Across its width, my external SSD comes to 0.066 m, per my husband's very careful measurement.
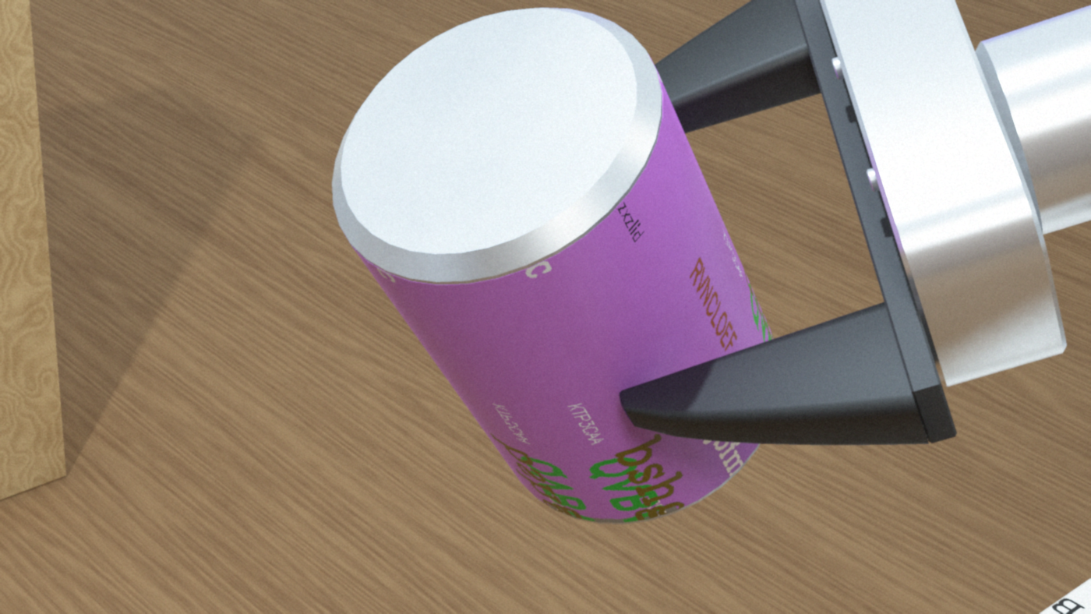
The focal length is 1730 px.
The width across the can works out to 0.071 m.
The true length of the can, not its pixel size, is 0.125 m.
